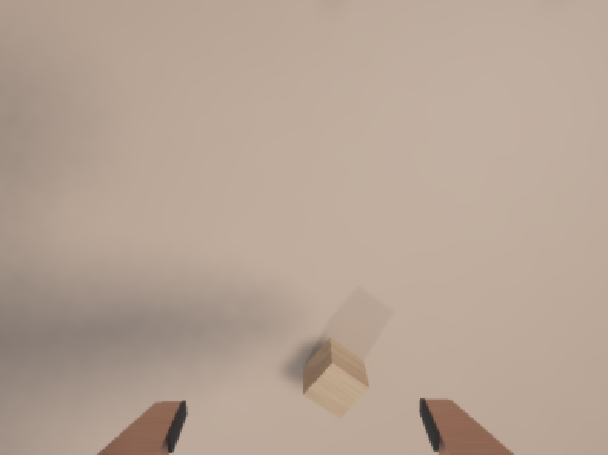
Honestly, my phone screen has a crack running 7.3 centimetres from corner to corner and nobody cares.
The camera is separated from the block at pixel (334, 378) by 19.6 centimetres.
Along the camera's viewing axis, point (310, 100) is 18.2 centimetres out.
